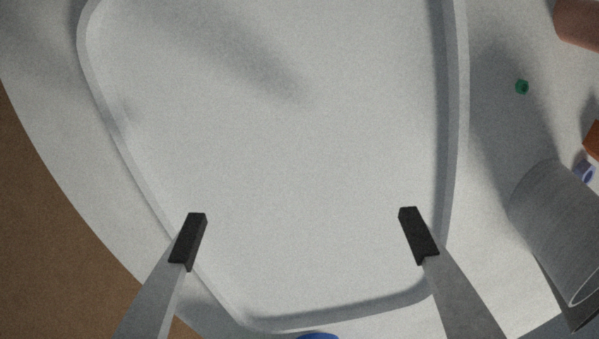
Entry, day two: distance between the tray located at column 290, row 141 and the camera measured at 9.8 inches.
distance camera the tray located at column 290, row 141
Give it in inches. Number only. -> 9.8
